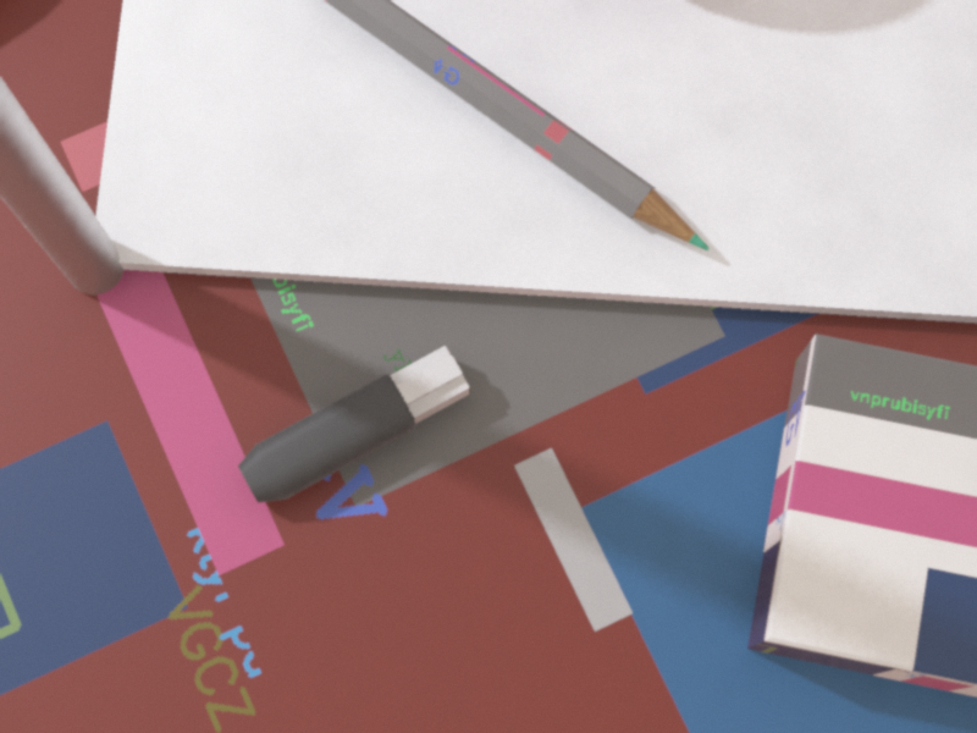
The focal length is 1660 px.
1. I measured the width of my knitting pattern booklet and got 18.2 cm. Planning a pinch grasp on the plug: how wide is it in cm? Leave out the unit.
1.4
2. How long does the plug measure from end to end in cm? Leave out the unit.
5.5
